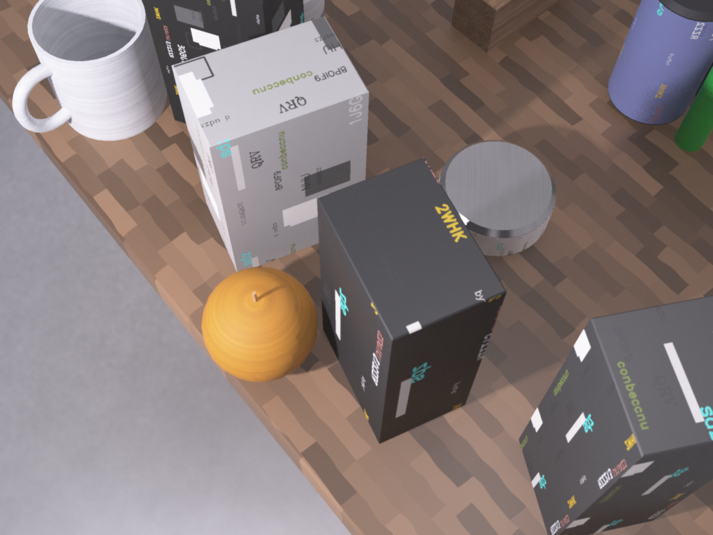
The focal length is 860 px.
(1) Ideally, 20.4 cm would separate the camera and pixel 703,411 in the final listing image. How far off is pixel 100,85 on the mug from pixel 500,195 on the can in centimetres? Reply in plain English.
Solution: Around 29.9 cm, point to point.
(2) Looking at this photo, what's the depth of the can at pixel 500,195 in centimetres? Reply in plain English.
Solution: About 61.9 cm from the camera.
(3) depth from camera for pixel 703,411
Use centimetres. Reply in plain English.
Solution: 38.2 cm from the camera.
